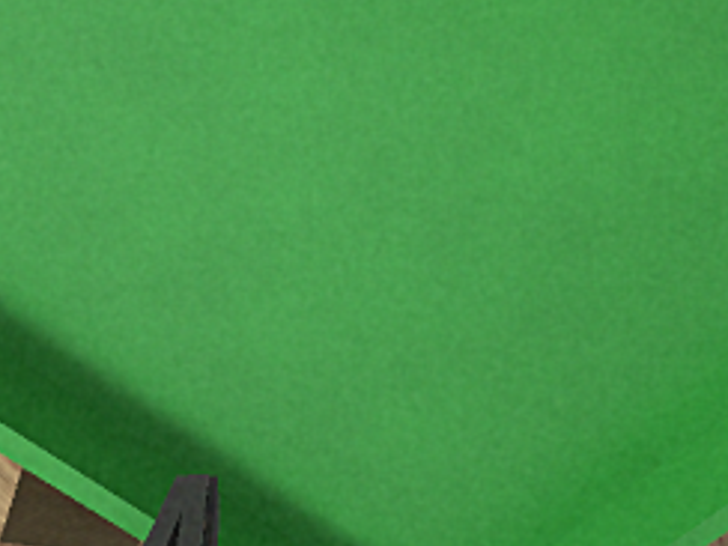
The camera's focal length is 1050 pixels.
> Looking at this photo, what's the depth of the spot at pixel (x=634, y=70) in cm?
approx. 20.5 cm
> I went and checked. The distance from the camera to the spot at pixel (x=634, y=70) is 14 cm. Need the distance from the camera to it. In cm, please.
14 cm
